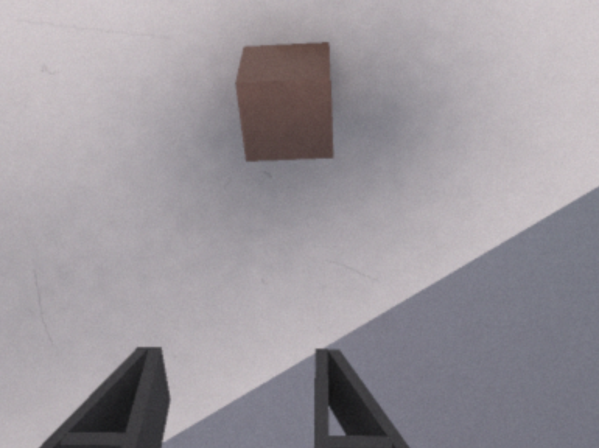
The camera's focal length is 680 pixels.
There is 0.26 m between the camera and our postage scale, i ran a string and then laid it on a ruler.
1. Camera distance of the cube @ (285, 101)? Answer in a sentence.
The depth is 0.188 m.
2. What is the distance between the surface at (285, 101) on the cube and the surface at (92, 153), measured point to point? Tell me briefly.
About 0.081 m.
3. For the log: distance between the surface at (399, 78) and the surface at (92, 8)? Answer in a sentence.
I get 0.096 m.
